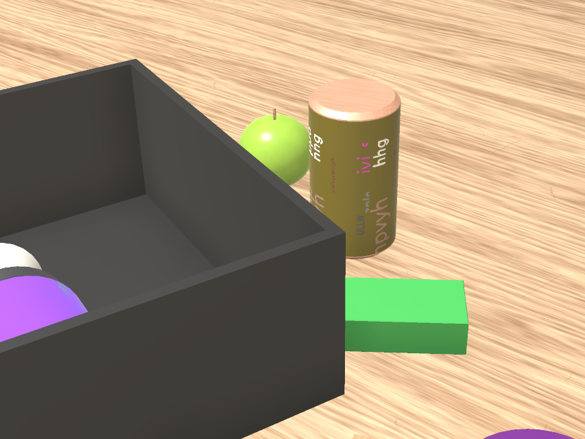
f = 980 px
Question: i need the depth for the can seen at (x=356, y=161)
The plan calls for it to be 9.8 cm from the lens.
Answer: 68.7 cm.

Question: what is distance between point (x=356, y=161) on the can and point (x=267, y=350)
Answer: 18.4 cm.

